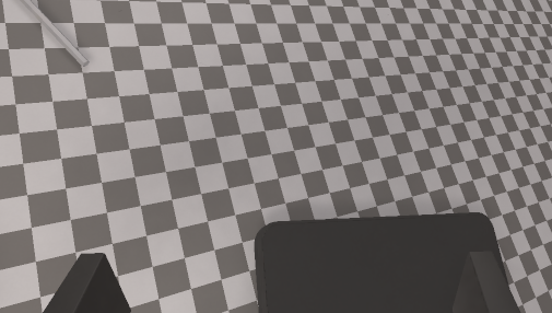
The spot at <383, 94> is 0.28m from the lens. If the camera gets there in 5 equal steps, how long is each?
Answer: 0.056m
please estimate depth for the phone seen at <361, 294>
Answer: approximately 0.219m
